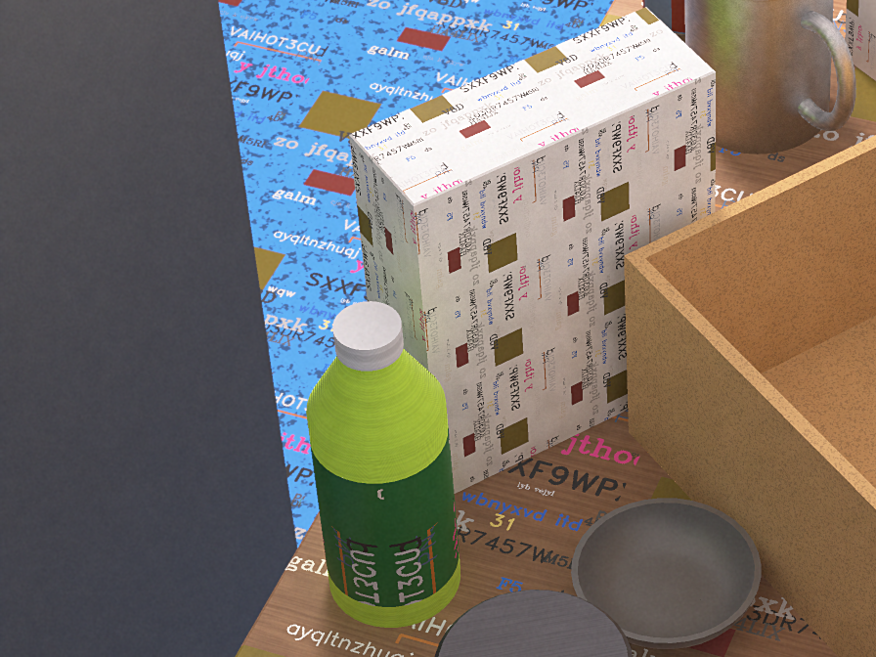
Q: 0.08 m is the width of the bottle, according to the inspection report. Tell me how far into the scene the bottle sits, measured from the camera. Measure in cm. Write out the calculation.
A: Physical size ≈ 8.0 cm (from the question)
Opposite edges: (314, 472), (450, 455)
Size in pixels = √((450 − 314)² + (472 − 455)²) = 137 px
Focal length ≈ 2980 px
Depth = focal length × physical size ÷ size in pixels = 2980 × 8.0 ÷ 137 = 174.0 cm
